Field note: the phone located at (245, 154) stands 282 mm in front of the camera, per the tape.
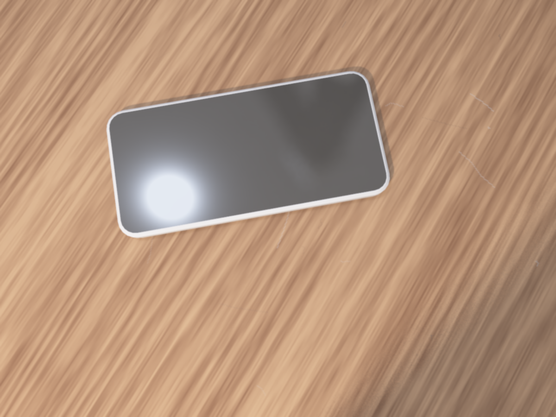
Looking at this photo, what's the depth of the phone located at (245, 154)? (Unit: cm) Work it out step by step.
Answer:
Distance = 28.2 cm (your figure)
There's nothing to calculate: the depth is 28.2 cm.
